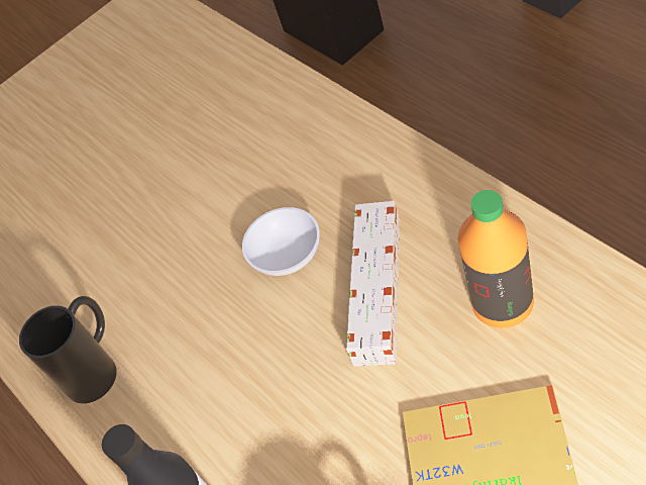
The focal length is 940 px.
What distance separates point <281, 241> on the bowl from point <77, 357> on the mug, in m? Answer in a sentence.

The Euclidean distance from point <281, 241> on the bowl to point <77, 357> on the mug measures 0.28 metres.

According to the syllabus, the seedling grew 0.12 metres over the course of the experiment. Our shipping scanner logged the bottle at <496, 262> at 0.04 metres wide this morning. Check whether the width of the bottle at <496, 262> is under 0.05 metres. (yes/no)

yes

